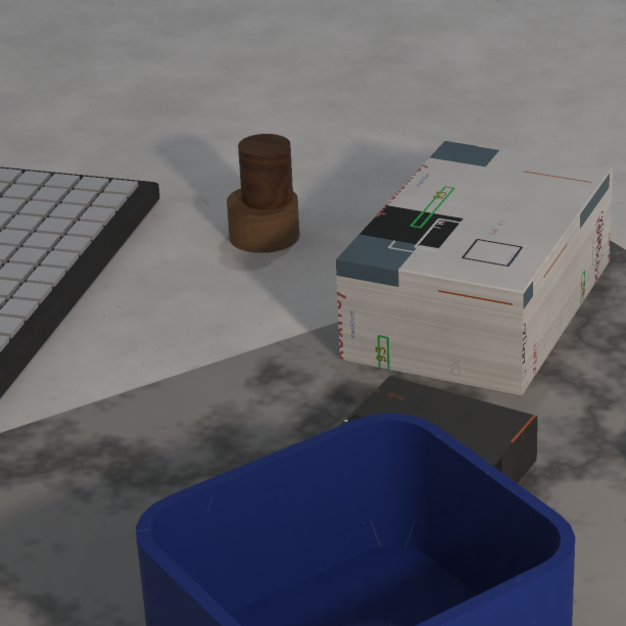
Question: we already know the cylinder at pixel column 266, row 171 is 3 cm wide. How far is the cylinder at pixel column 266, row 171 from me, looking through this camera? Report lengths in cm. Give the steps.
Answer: True size ≈ 3.0 cm, as given
Edges: (240, 173), (291, 170)
Size in the image = √((291 − 240)² + (173 − 170)²) = 51 px
Focal length ≈ 1880 px
Distance = focal length × true size / size in the image = 1880 × 3.0 / 51 = 110.6 cm
